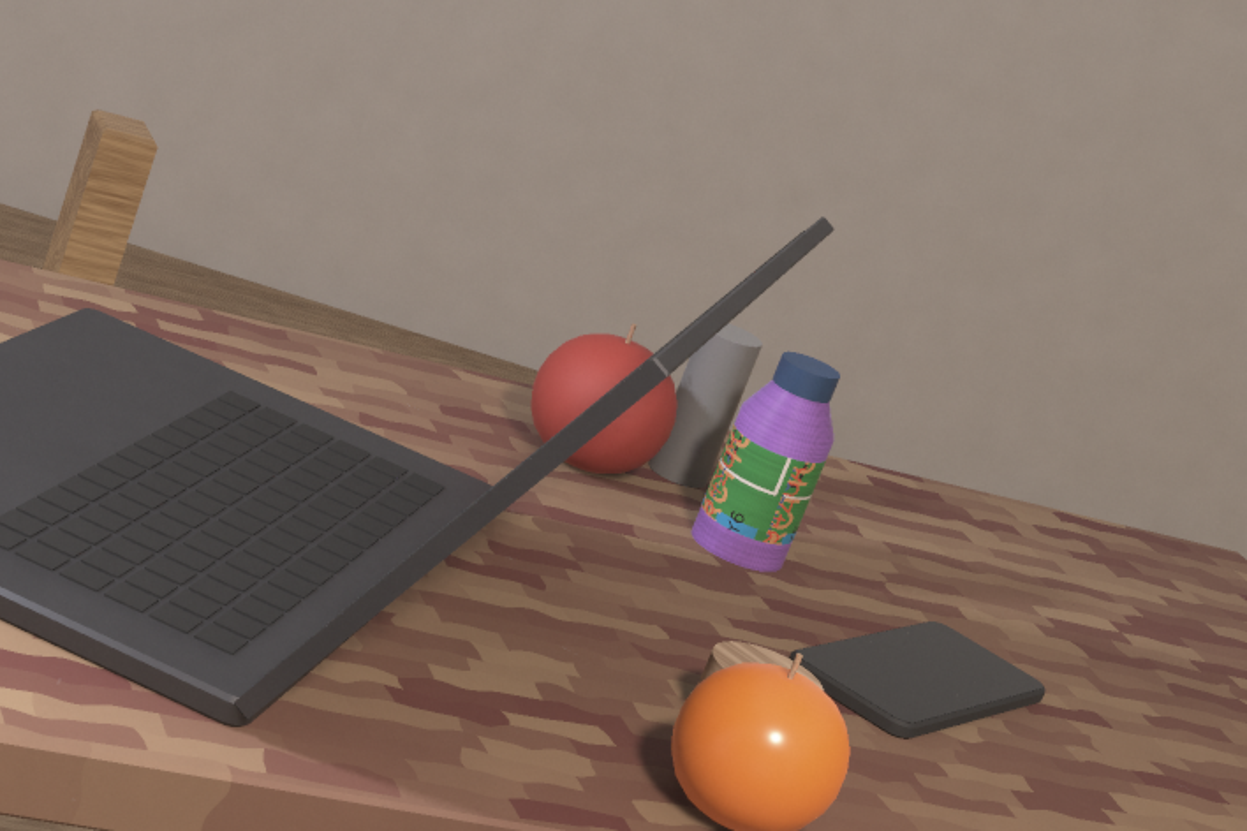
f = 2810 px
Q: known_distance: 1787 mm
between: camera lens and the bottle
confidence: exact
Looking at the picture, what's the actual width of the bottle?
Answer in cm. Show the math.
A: Depth = 178.7 cm (as stated)
Opposite edges: (726, 442), (818, 478)
Size in pixels = √((818 - 726)² + (478 - 442)²) = 99 px
Actual size = depth × size in pixels / focal length = 178.7 × 99 / 2810 = 6.3 cm
